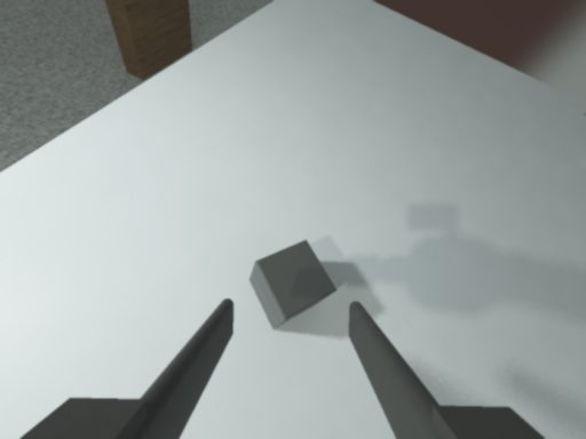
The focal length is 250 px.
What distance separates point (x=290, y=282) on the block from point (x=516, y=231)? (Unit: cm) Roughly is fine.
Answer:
~45cm
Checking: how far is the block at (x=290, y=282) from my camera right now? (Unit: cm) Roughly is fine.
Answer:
~22cm
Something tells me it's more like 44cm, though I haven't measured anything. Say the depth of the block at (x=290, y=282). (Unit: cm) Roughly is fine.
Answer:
~22cm
